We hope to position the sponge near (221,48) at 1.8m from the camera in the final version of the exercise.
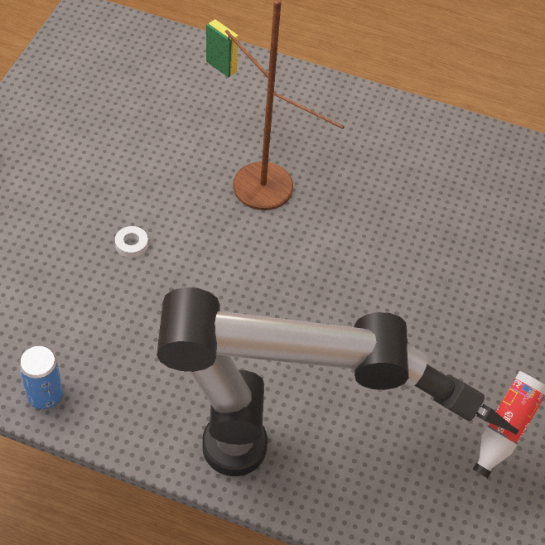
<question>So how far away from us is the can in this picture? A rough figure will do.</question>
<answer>The depth is 1.9m.</answer>
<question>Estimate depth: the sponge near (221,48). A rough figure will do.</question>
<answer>That's 2.2m.</answer>
